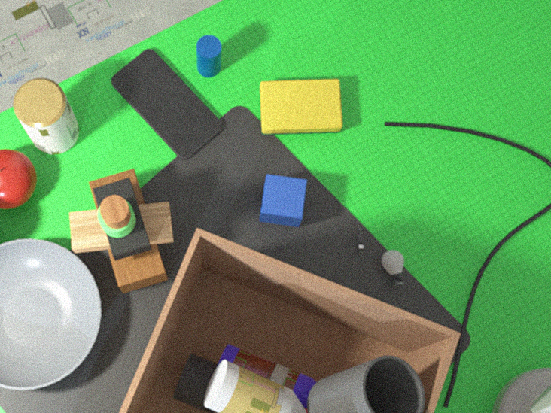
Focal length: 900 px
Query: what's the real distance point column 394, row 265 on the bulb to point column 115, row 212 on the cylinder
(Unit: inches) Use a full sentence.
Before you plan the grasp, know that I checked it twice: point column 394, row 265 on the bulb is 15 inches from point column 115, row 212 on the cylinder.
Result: As the crow flies, point column 394, row 265 on the bulb to point column 115, row 212 on the cylinder is 15 inches.
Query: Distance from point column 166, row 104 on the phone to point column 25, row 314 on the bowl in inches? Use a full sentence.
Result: The Euclidean distance from point column 25, row 314 on the bowl to point column 166, row 104 on the phone measures 13 inches.
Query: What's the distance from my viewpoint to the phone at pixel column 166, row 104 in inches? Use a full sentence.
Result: The camera sees the phone at pixel column 166, row 104 at a depth of 48 inches.
